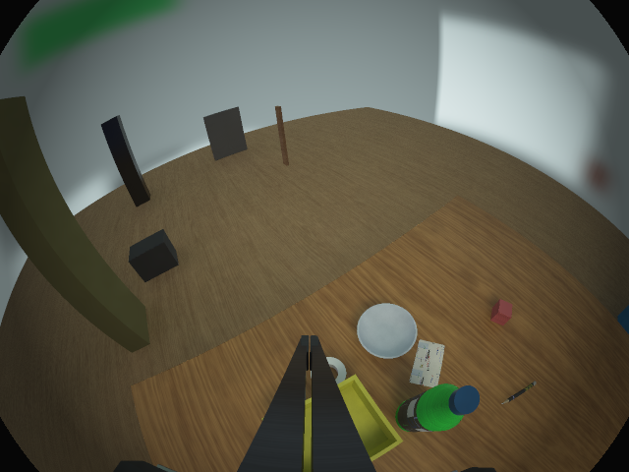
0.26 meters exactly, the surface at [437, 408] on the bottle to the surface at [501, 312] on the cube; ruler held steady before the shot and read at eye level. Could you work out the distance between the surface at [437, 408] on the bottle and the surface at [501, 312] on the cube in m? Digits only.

0.26

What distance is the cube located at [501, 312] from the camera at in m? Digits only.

0.28

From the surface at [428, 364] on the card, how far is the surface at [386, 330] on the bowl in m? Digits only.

0.09

